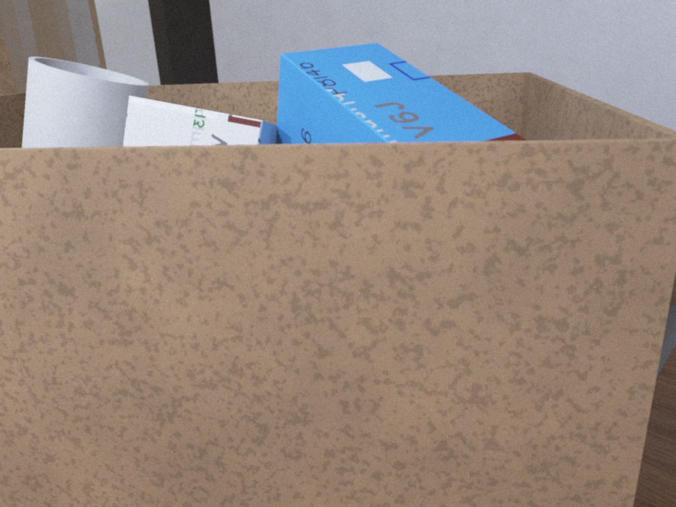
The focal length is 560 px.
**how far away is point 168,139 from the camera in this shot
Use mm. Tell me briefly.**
308mm from the camera.

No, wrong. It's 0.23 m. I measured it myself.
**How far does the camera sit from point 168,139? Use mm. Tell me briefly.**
Based on your figure, 230mm.

